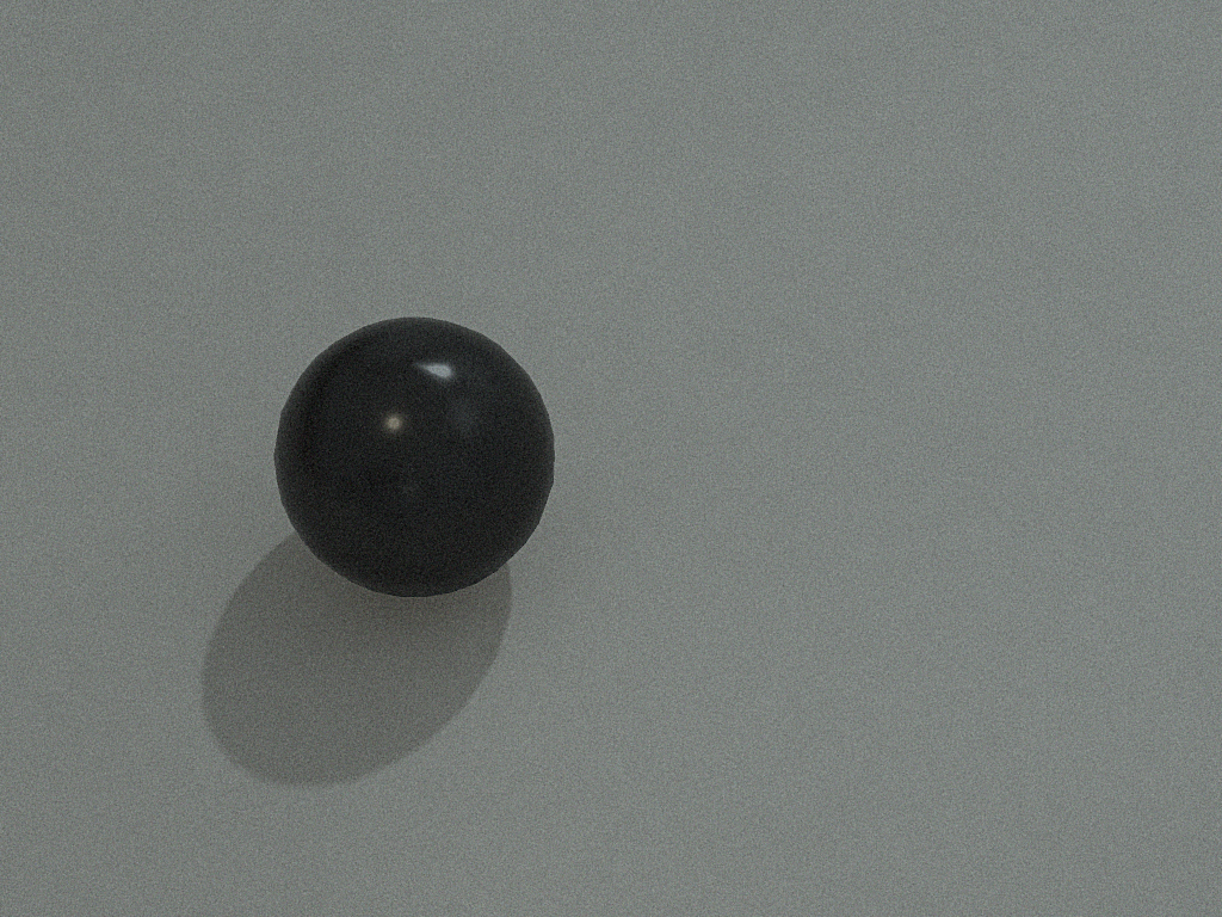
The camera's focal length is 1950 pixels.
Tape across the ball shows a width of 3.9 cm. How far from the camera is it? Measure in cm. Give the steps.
True size = 3.9 cm (from the question)
Endpoints: (315, 358), (512, 555)
Apparent size = √((512 − 315)² + (555 − 358)²) = 279 px
Distance = focal length × true size / apparent size = 1950 × 3.9 / 279 = 27.3 cm
